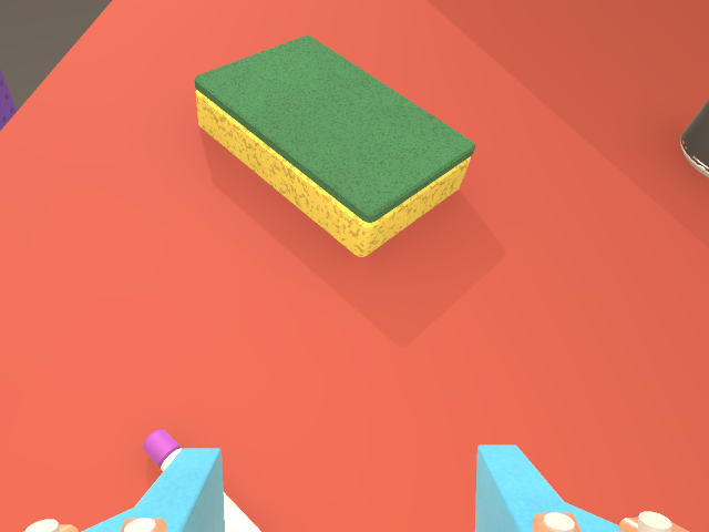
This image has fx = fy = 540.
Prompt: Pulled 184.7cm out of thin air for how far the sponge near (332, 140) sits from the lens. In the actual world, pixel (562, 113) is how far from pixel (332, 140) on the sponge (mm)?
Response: I get 169 millimetres.

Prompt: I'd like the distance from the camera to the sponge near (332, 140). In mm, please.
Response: I'd say 236 millimetres.

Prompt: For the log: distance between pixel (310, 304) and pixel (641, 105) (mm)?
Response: I get 270 millimetres.

